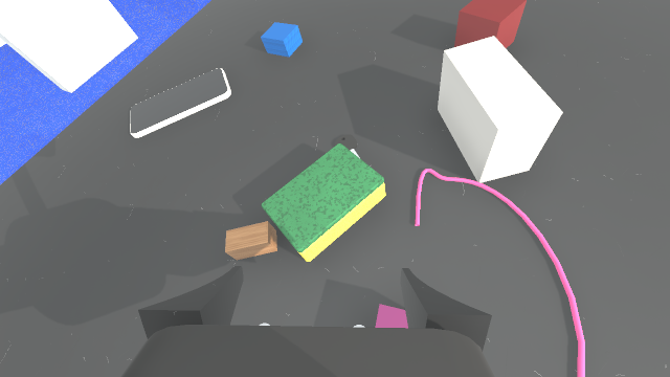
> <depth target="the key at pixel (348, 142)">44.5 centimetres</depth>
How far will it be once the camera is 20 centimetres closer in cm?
24.5 centimetres.
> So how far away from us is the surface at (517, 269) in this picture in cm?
31.2 centimetres.
